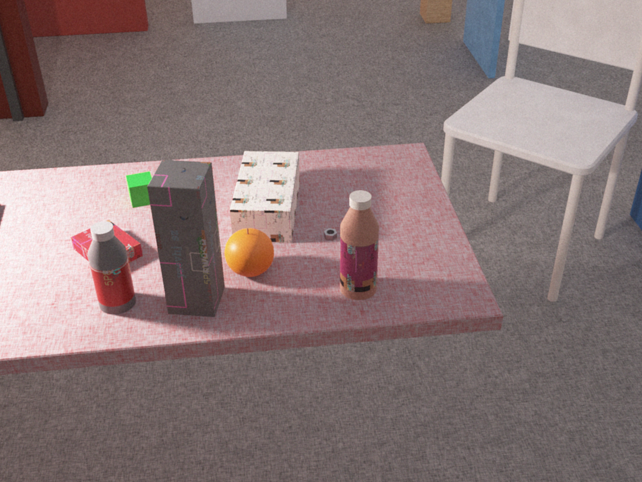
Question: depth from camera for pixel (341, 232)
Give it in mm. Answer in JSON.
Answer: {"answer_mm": 1107}

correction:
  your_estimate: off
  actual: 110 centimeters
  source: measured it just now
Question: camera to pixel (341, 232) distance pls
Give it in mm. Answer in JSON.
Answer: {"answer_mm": 1100}

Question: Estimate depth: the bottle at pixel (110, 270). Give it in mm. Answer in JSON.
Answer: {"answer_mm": 1084}

